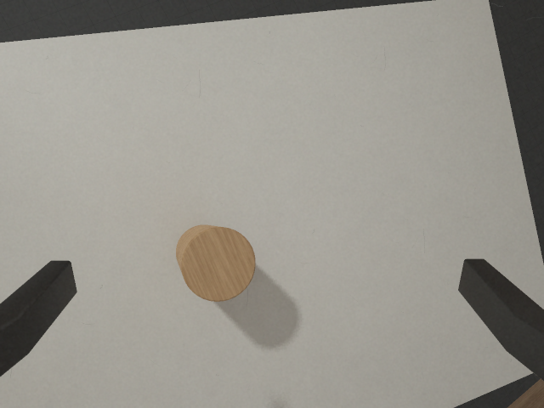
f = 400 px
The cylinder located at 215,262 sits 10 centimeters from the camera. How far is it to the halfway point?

5 centimeters

